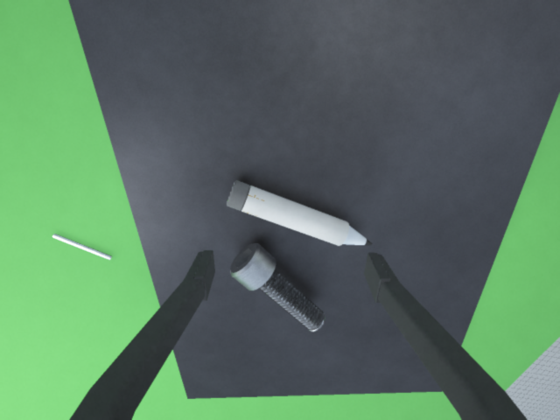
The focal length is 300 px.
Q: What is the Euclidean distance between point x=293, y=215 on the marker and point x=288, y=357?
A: 6.9 inches
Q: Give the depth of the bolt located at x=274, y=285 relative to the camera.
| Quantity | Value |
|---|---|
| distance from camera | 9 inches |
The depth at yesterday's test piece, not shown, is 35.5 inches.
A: 9 inches
